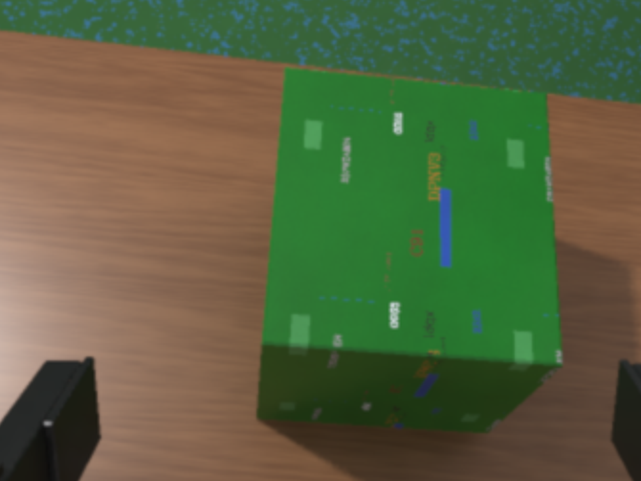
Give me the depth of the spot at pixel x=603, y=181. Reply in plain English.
About 0.38 metres.

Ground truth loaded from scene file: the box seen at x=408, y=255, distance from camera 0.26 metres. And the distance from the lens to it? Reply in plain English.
0.26 metres, going by the figure you gave.

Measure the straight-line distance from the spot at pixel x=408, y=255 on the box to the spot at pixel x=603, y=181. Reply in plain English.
I get 0.15 metres.

